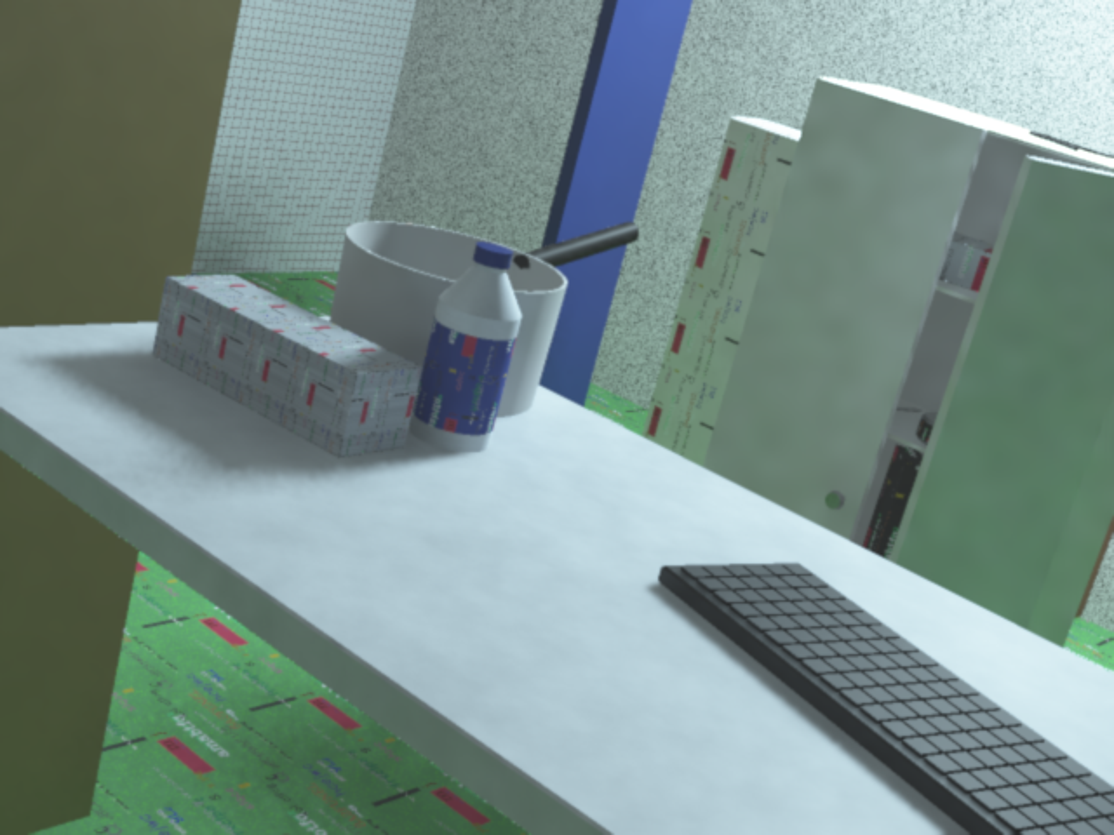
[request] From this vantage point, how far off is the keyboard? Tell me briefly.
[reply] 101.6 cm, roughly.
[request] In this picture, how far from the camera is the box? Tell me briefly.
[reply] 124.2 cm from the camera.
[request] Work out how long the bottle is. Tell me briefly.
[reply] Around 16.6 cm long.
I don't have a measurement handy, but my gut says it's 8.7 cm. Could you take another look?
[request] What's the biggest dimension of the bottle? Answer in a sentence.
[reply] That's around 16.6 cm.
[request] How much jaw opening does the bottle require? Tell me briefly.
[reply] Looks like 6.4 cm.
